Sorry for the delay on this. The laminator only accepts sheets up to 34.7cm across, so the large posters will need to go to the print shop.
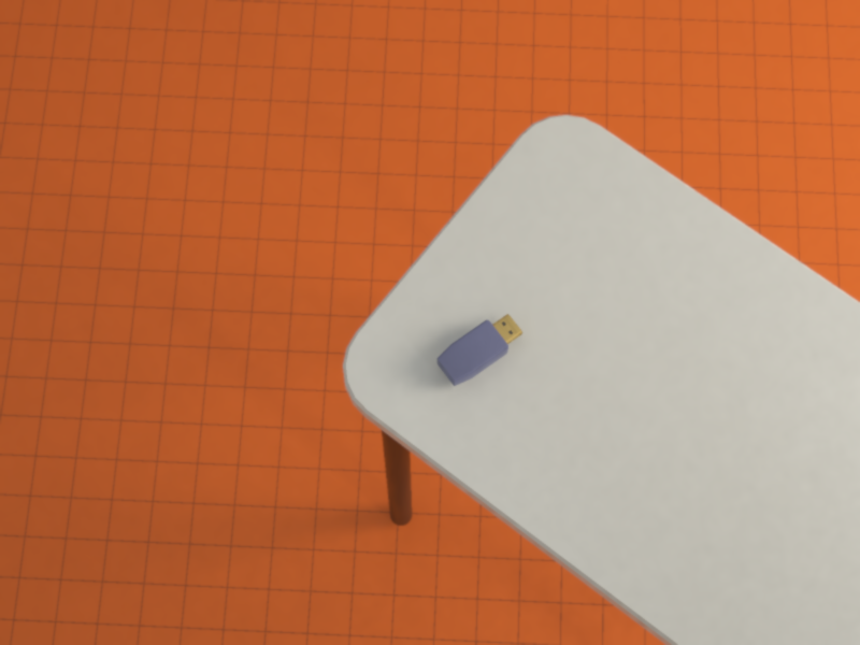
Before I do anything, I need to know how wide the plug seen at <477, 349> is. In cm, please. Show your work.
Distance from the camera ≈ 47.3 cm
Endpoints: (468, 331), (490, 363)
Size in the image = √((490 - 468)² + (363 - 331)²) = 39 px
Focal length ≈ 1490 px
True size = distance from the camera × size in the image / focal length = 47.3 × 39 / 1490 = 1.2 cm
